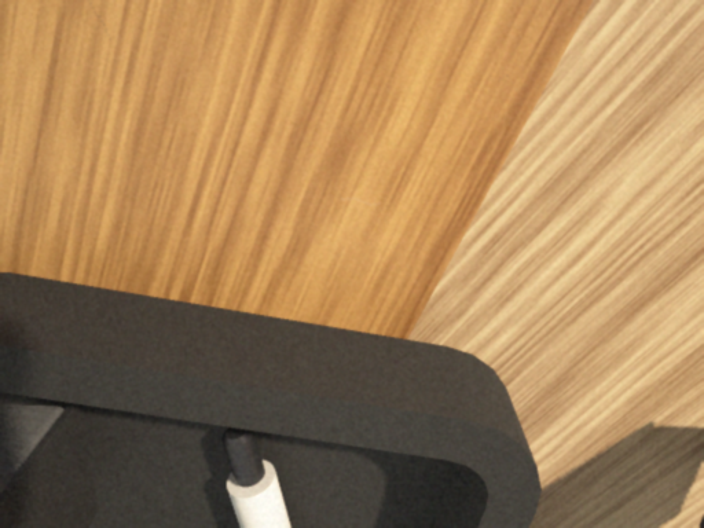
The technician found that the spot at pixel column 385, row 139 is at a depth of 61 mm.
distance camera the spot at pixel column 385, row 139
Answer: 61 mm.
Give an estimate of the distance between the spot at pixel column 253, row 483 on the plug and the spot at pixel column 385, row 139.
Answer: 48 mm.
